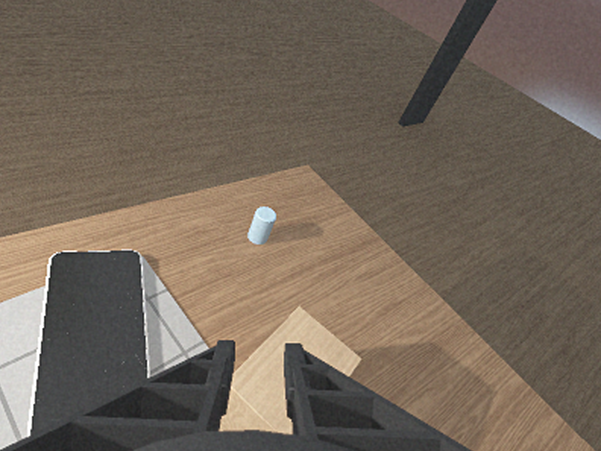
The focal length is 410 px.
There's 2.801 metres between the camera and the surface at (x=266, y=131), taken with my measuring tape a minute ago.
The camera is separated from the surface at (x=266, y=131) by 2.801 metres.
